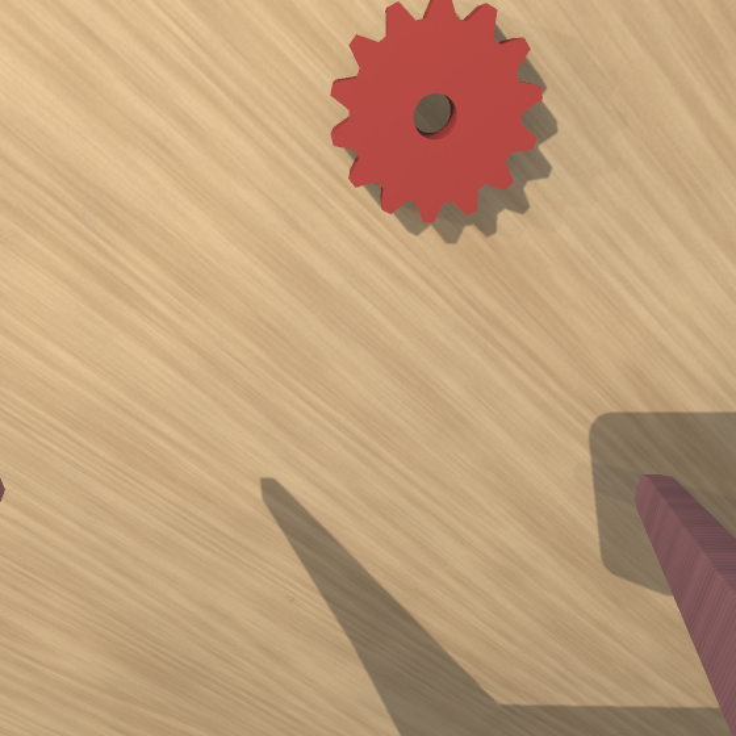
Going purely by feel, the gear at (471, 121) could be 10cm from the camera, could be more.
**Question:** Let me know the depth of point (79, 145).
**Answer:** ~13.6cm.

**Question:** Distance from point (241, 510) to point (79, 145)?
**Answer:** ~11cm.

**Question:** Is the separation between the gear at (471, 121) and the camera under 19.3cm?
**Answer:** Yes.

